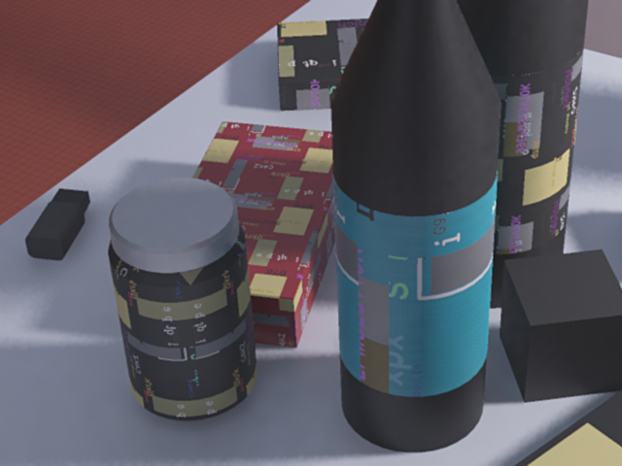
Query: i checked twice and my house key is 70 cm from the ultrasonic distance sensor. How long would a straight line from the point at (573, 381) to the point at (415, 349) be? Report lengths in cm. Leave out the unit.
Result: 11.1
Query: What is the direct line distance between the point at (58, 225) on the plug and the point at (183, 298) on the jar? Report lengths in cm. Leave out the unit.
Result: 20
